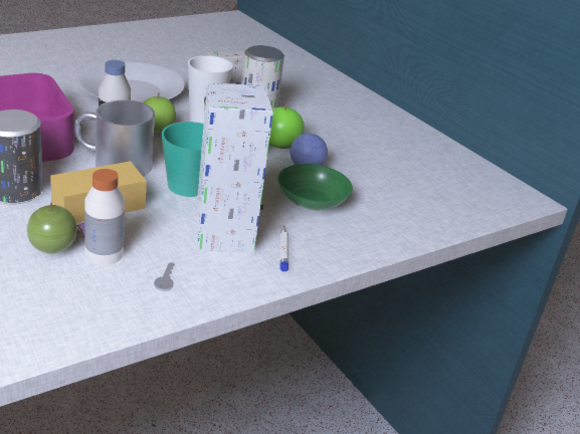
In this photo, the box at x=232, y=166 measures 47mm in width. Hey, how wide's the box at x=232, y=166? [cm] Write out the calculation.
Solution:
Physical size = 4.7 cm (given)
No estimate is needed, so the answer is 4.7 cm.
